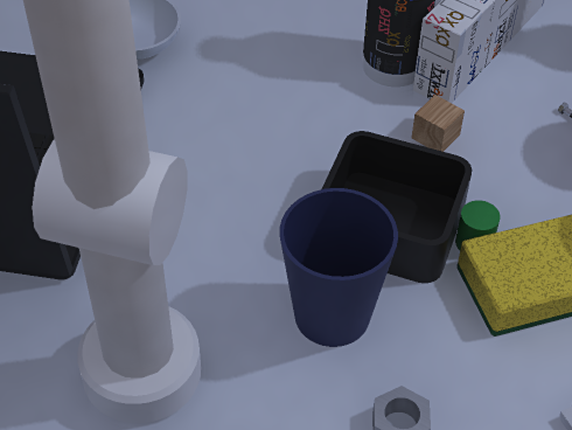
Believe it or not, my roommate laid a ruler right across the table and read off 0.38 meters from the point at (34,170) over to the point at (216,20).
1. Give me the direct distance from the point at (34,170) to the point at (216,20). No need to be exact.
It's 0.38 meters, as stated.
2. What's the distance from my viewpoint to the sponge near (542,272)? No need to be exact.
0.83 meters from the camera.
